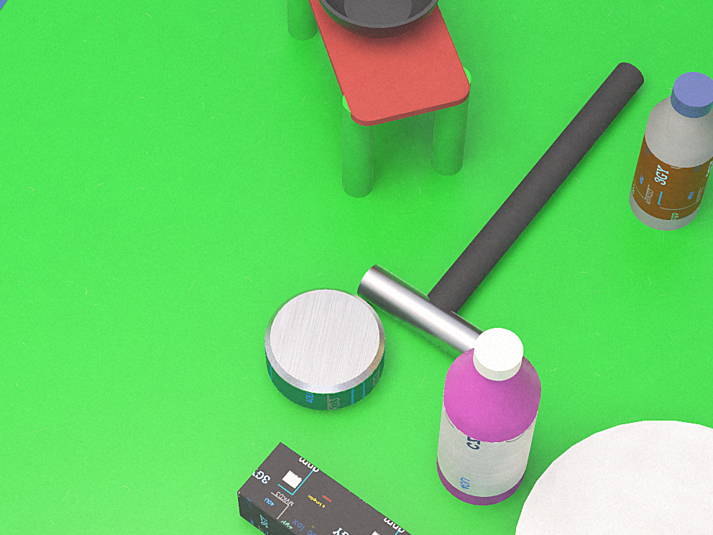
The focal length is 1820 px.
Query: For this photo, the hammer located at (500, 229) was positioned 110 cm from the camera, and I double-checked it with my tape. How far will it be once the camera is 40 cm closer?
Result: 70 cm
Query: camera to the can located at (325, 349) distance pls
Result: roughly 104.8 cm
